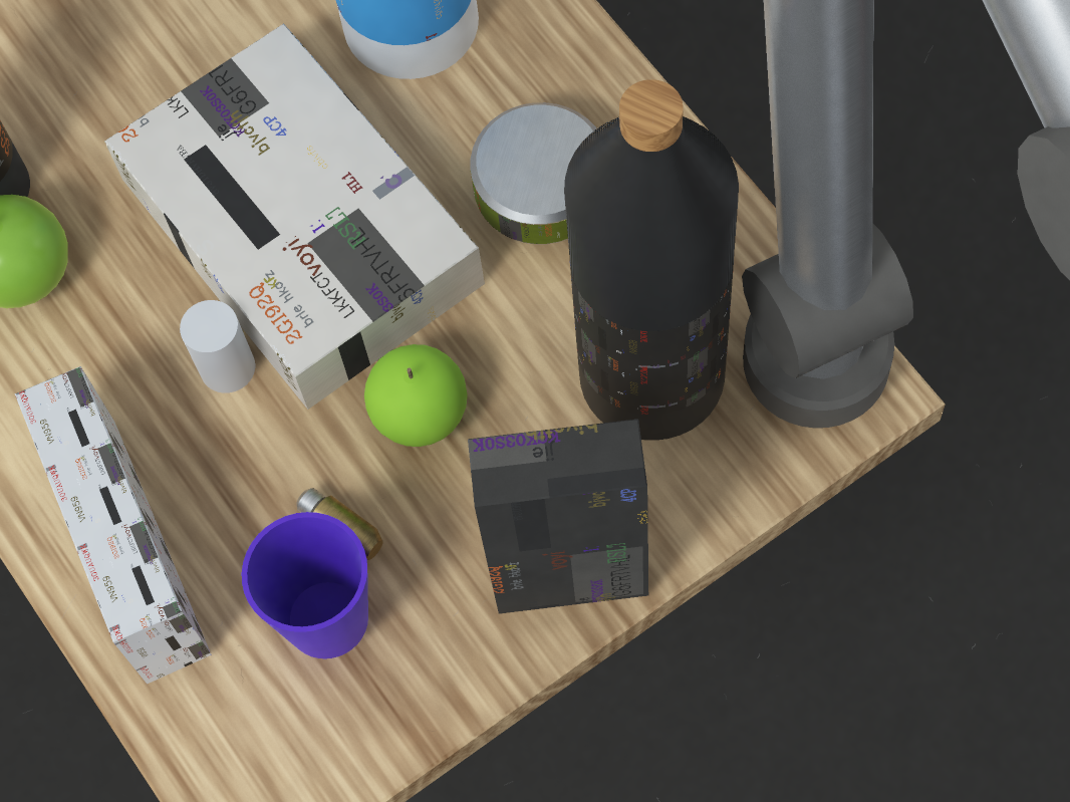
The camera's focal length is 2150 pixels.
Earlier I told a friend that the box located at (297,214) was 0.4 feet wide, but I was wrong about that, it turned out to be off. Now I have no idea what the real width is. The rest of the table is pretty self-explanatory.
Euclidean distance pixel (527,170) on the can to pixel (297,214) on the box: 0.5 feet
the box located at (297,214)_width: 0.5 feet
